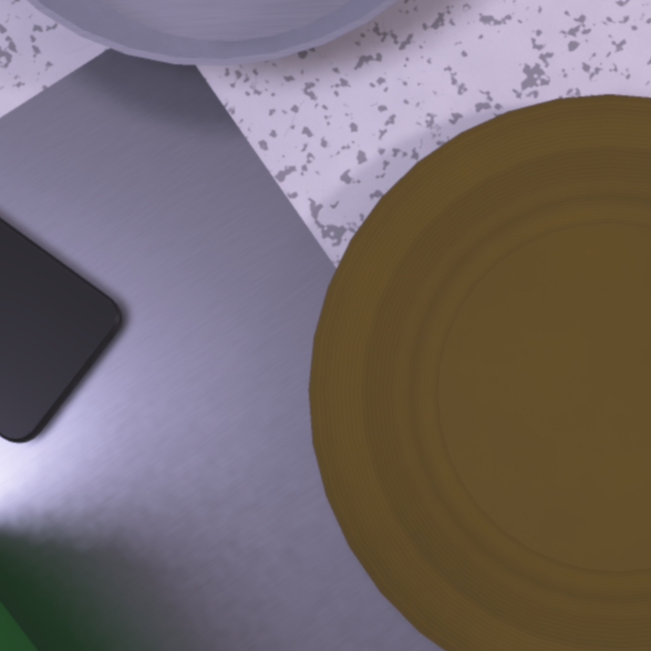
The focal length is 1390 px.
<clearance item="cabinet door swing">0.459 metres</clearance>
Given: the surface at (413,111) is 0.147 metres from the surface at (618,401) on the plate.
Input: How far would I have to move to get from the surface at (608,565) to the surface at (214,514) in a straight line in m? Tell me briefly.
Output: Straight line: 0.156 metres.
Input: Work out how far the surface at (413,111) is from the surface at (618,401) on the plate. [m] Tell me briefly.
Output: 0.147 metres
